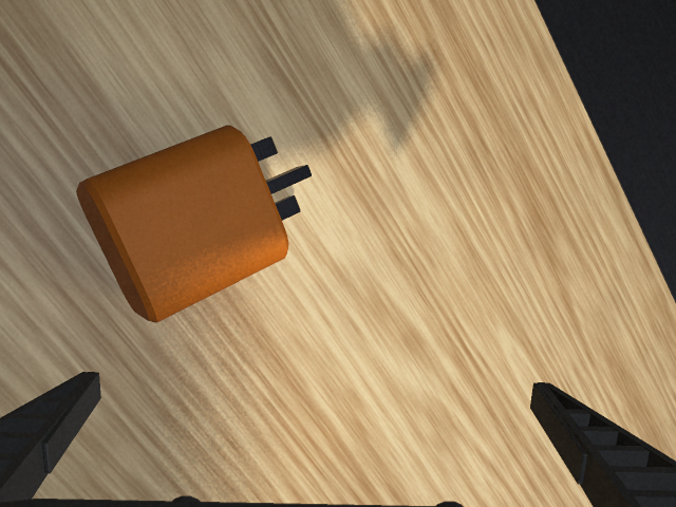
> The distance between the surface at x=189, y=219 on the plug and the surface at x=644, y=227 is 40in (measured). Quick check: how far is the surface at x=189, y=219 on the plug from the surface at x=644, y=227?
40in
